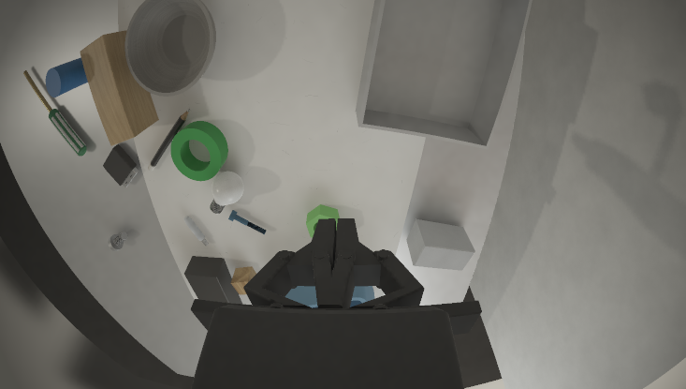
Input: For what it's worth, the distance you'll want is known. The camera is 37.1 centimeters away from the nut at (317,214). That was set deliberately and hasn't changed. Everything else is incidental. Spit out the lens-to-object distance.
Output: 37.1 centimeters
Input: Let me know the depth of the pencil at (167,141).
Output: 31.6 centimeters
